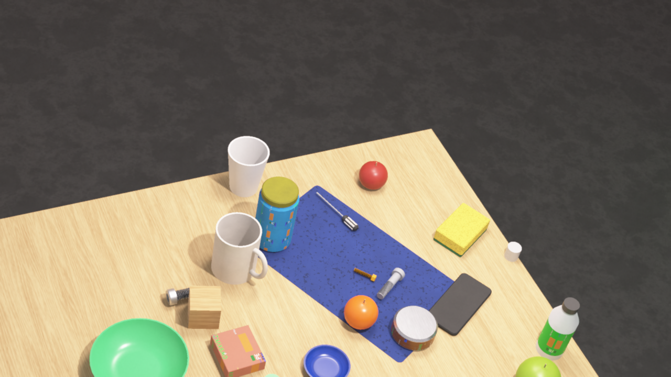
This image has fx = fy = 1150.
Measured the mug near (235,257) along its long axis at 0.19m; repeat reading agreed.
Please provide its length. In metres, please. 0.19m
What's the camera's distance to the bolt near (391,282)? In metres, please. 3.11m
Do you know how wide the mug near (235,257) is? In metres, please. 0.13m
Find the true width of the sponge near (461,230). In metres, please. 0.1m
